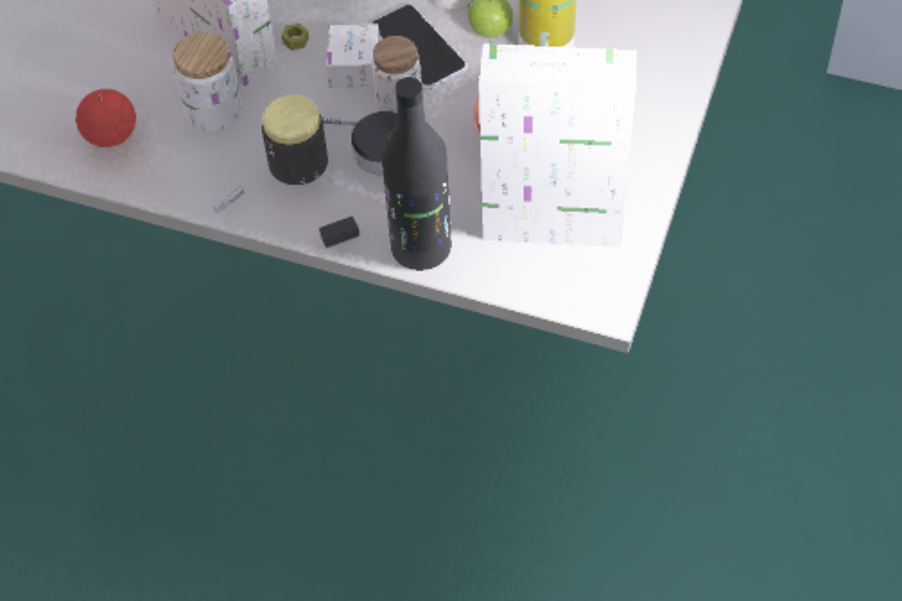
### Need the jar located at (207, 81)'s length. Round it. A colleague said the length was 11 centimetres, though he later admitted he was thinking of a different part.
13 centimetres.

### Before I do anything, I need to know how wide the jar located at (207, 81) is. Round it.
7 centimetres.

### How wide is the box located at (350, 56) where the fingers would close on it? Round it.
6 centimetres.

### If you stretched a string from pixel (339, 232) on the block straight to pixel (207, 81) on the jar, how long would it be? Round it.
26 centimetres.

